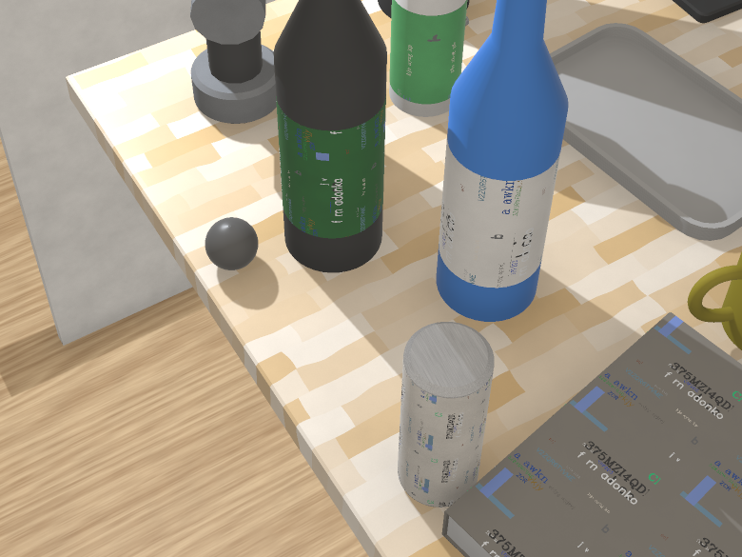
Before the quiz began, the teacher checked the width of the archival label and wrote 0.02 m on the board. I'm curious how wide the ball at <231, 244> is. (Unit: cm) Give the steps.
Distance from the camera ≈ 88.7 cm
Endpoints: (212, 262), (250, 224)
Apparent size = sqrt((250 - 212)^2 + (262 - 224)^2) = 54 px
Focal length ≈ 1200 px
Real size = distance from the camera * apparent size / focal length = 88.7 * 54 / 1200 = 4.0 cm
